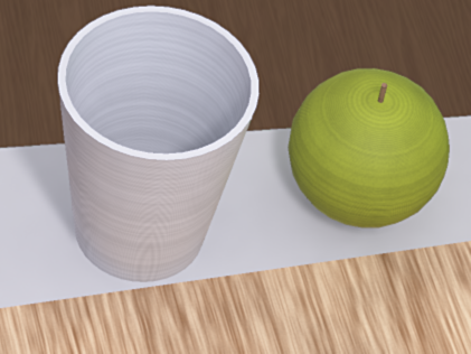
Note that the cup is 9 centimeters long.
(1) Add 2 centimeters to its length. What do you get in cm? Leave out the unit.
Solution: 11
